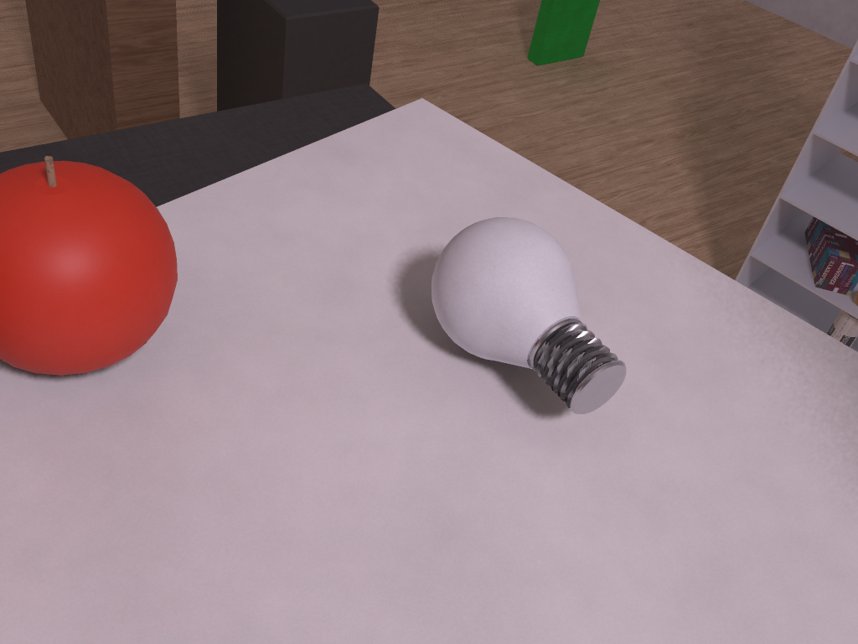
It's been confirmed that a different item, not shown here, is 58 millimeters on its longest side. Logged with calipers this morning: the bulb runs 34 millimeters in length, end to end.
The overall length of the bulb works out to 34 millimeters.
